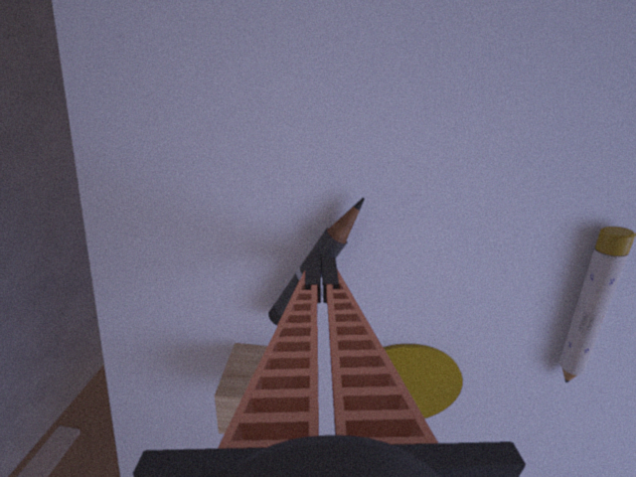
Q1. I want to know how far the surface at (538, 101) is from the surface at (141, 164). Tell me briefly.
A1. Somewhere around 22.3 cm.

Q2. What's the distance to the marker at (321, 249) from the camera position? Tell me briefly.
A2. About 16.8 cm.

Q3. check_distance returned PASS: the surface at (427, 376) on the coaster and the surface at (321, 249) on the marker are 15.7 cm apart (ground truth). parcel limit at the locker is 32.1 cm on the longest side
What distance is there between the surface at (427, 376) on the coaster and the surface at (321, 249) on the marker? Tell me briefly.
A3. 15.7 cm

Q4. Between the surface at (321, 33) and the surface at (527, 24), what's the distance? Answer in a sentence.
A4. It comes to 9.6 cm.

